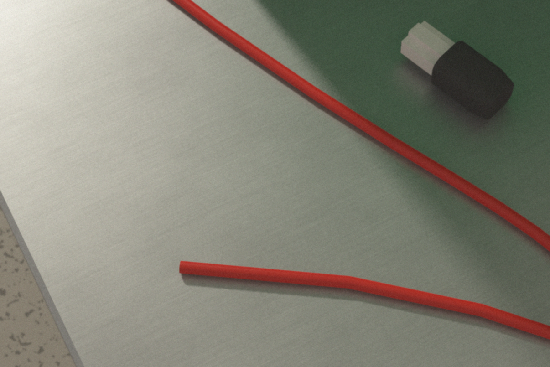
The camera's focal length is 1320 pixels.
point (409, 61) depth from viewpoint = 0.449 m
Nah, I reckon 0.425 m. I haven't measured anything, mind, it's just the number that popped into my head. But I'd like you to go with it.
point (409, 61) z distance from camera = 0.449 m
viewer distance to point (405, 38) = 0.442 m
